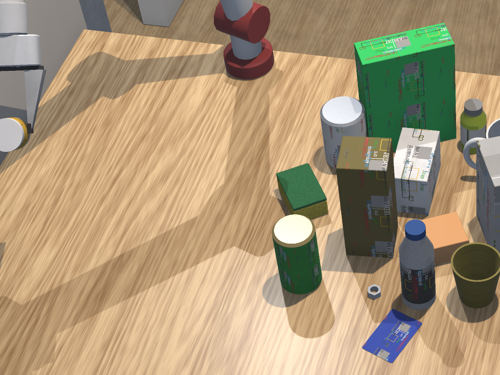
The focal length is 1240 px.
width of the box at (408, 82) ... 16 centimetres.
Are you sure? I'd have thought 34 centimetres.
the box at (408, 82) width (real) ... 16 centimetres.
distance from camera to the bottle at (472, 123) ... 204 centimetres.
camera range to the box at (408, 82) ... 200 centimetres.
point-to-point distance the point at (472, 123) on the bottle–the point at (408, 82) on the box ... 13 centimetres.
